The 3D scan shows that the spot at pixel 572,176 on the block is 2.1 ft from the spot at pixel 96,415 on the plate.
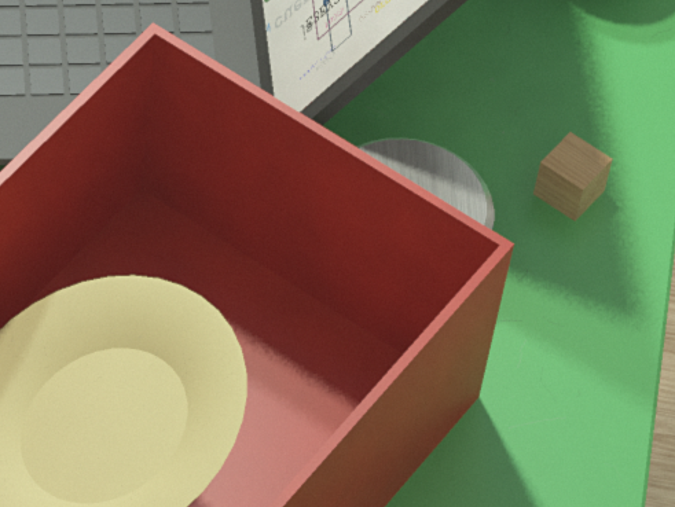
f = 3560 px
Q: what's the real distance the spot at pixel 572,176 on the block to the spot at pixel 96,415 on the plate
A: Straight line: 2.1 ft.
